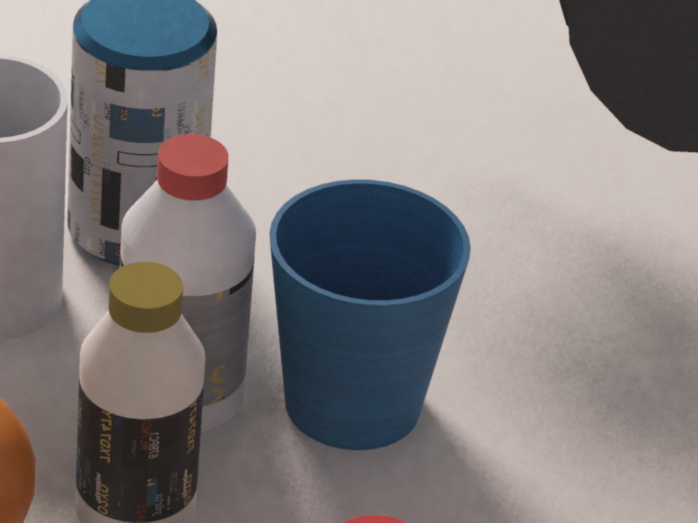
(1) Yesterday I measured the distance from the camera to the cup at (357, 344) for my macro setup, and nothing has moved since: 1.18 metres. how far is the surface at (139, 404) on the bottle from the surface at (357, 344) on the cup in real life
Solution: 0.1 metres
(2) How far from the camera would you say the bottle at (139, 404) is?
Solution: 1.13 metres
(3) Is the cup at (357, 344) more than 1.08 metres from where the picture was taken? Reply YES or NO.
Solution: YES
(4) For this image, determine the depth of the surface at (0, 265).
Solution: 1.24 metres
